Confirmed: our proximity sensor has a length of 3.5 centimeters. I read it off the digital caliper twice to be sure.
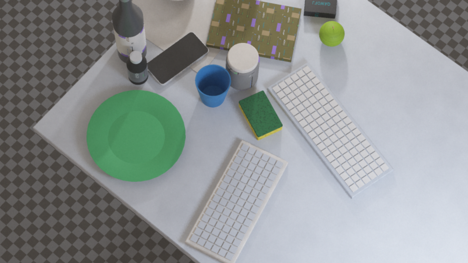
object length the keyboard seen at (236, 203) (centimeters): 30
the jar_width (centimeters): 8
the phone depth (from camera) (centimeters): 283
